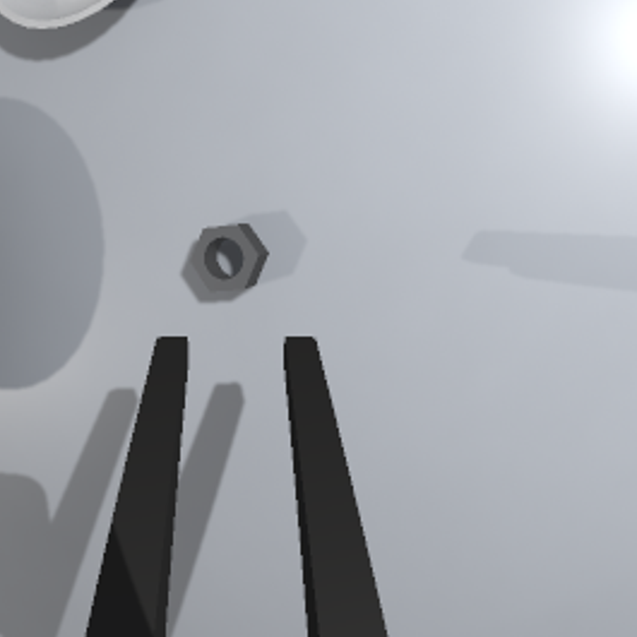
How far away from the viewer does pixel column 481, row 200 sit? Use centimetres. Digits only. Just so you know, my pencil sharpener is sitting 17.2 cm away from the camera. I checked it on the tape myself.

15.7

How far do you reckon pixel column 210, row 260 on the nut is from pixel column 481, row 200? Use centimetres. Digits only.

8.3

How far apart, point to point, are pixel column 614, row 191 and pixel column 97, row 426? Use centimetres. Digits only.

18.9

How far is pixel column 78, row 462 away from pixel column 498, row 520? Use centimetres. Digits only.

15.2

